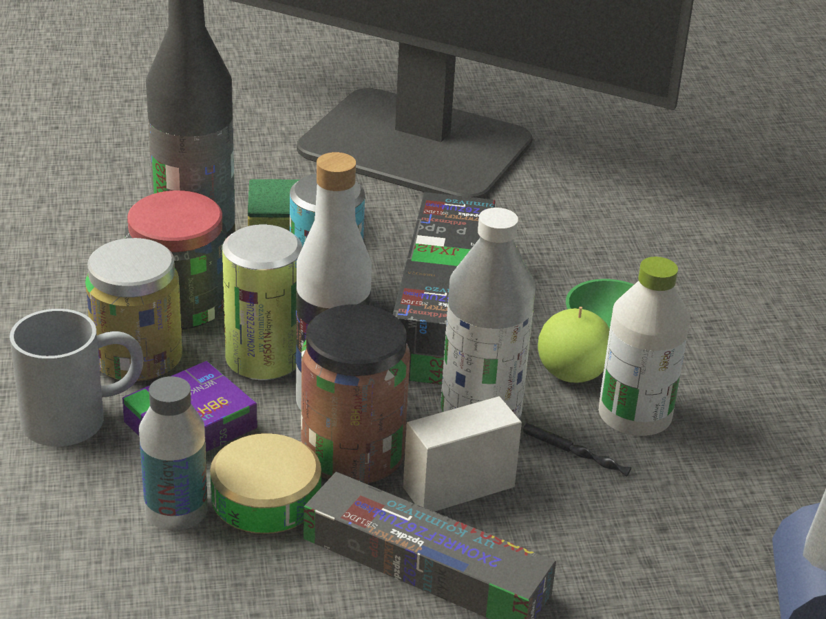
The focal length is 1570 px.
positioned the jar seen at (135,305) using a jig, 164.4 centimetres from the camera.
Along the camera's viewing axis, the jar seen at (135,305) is 164.4 centimetres out.
